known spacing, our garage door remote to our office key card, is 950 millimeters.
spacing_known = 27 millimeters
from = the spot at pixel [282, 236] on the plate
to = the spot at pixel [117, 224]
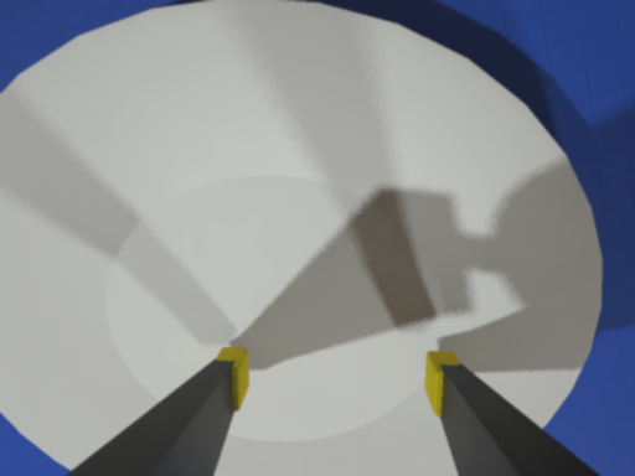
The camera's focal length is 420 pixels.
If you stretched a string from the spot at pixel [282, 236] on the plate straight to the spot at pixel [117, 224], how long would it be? 27 millimeters
